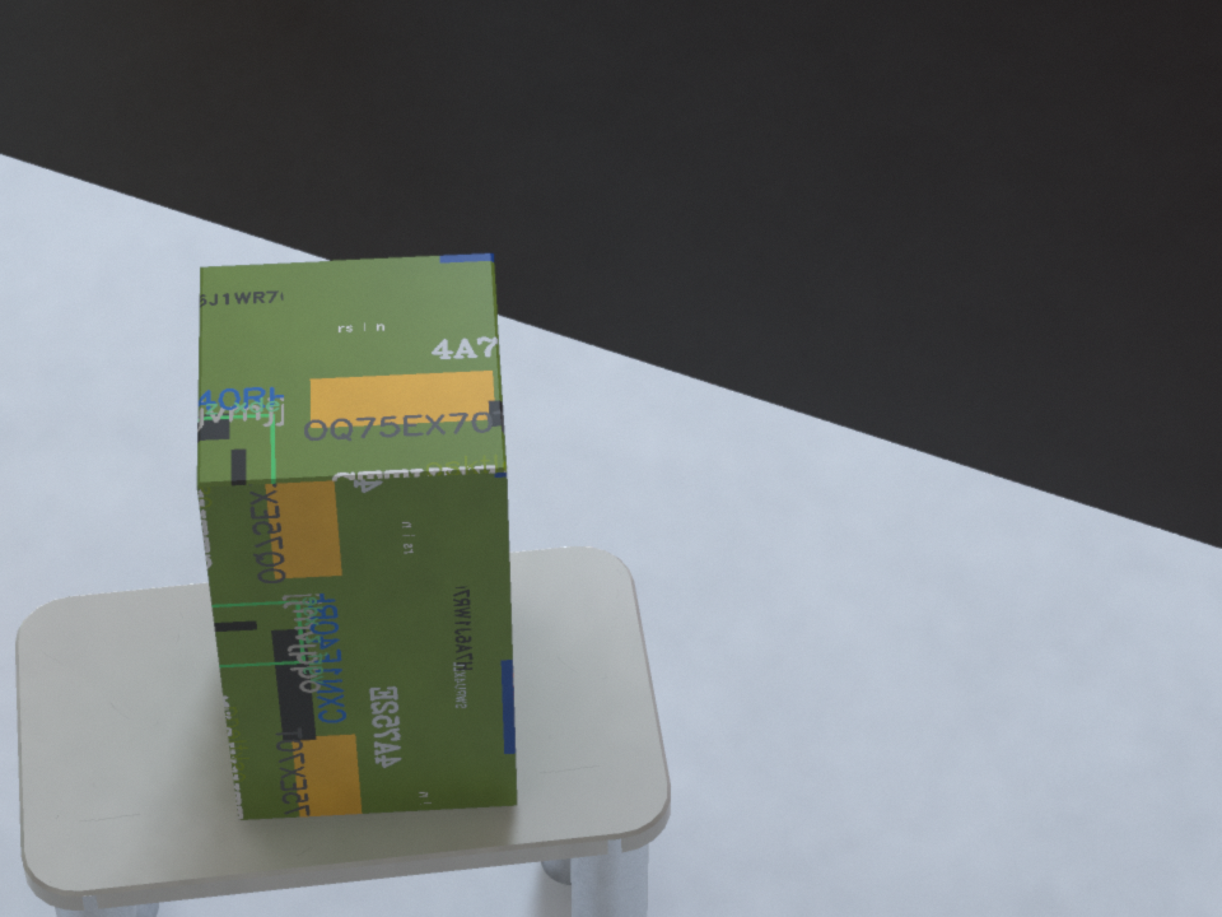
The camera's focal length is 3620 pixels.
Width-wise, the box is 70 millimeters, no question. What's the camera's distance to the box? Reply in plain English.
Depth: 831 millimeters.
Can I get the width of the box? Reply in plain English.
According to the information above, 70 millimeters.
